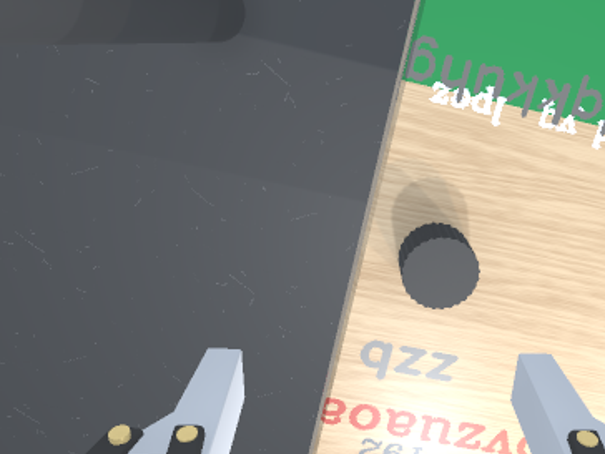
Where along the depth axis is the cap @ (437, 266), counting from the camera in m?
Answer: 0.241 m
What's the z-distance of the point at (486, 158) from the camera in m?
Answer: 0.245 m
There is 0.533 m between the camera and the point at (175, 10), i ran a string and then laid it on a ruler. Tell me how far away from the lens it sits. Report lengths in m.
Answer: 0.533 m
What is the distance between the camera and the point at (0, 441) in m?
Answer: 1.146 m
